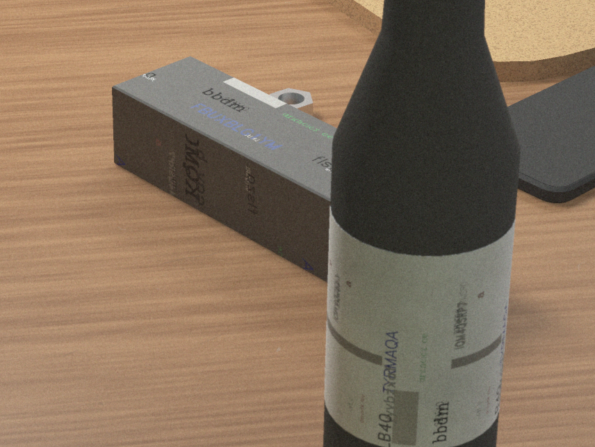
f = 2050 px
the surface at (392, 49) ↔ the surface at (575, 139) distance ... 327 mm
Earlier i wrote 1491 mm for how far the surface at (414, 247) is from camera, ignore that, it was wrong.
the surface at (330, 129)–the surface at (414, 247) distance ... 241 mm
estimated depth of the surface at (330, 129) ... 872 mm
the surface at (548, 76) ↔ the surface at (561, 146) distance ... 86 mm
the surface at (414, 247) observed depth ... 638 mm
